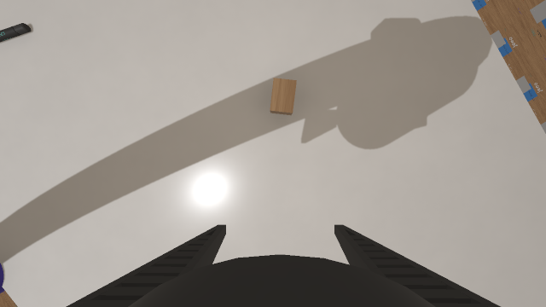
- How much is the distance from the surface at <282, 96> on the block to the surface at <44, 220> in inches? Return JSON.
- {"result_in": 14.6}
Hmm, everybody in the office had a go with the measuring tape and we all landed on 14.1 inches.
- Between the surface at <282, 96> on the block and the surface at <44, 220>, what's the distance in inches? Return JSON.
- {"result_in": 14.1}
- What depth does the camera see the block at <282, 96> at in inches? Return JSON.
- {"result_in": 9.1}
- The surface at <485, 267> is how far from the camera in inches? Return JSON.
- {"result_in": 10.6}
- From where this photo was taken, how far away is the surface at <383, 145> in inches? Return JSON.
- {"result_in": 10.2}
